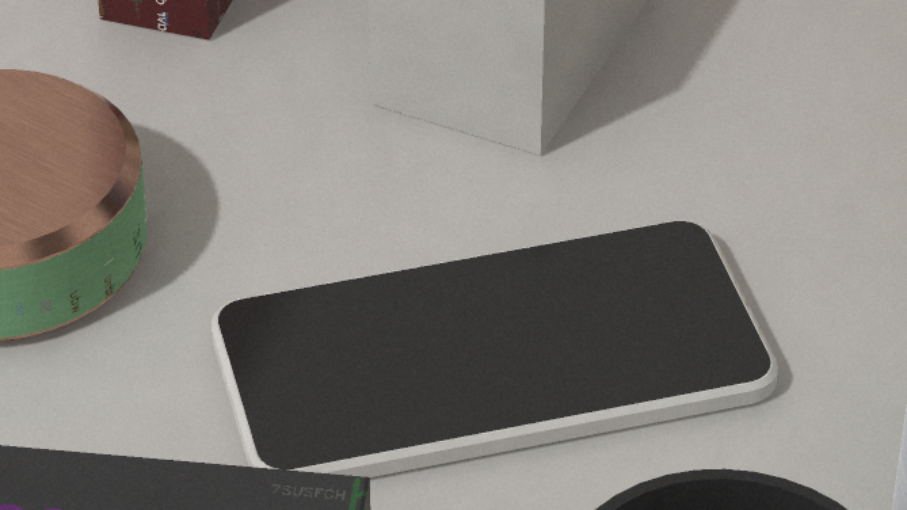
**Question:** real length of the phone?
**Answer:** I'd put the phone at 14.5 centimeters.

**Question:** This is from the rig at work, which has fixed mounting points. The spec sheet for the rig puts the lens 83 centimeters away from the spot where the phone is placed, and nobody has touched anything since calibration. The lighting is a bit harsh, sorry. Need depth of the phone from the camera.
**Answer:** It's 83 centimeters, as stated.

